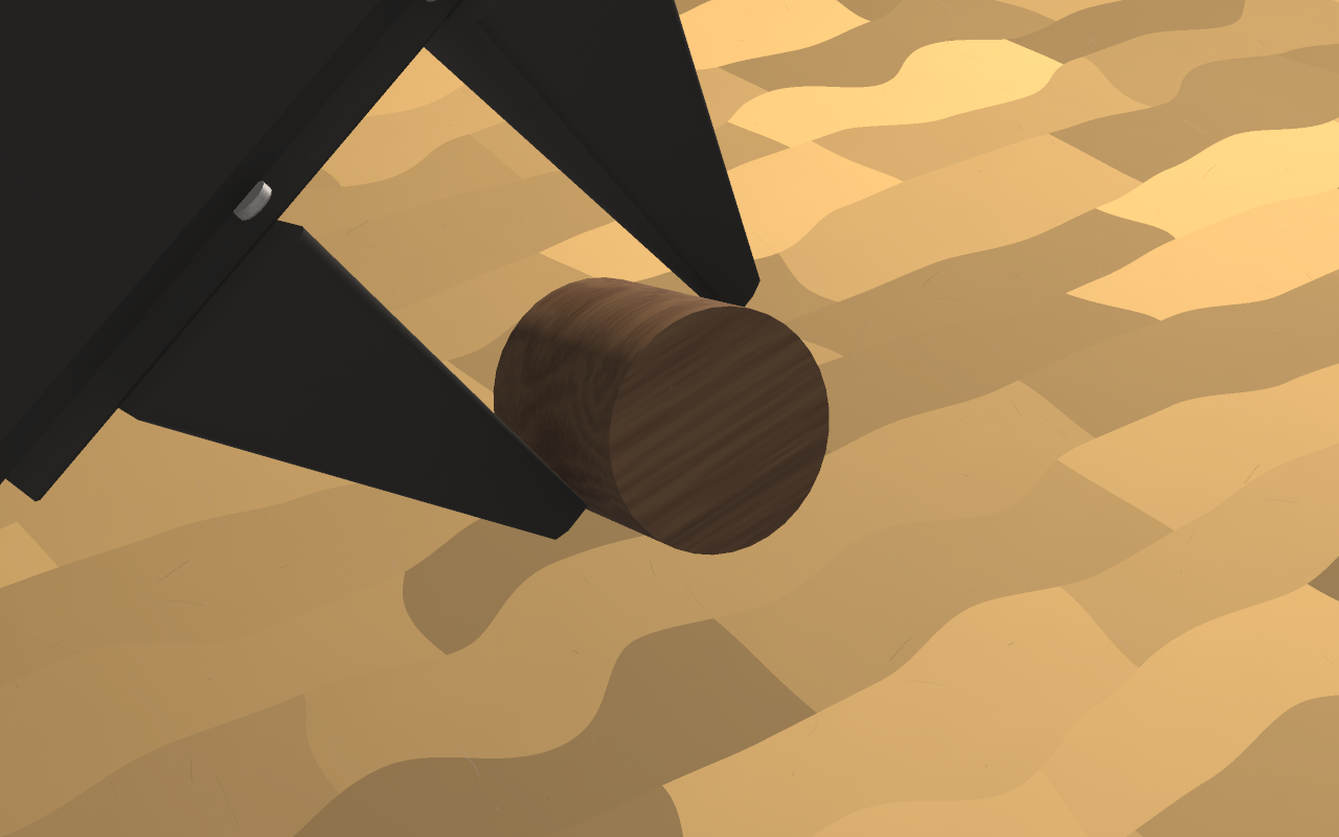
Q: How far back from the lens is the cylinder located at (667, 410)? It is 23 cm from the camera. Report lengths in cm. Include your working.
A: Depth ≈ 23.0 cm (your figure)
So the depth is 23.0 cm.
